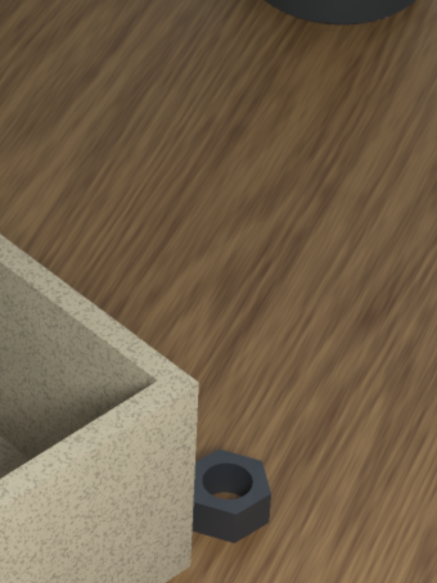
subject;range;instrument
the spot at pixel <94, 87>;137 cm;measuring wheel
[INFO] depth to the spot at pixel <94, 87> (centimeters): 137
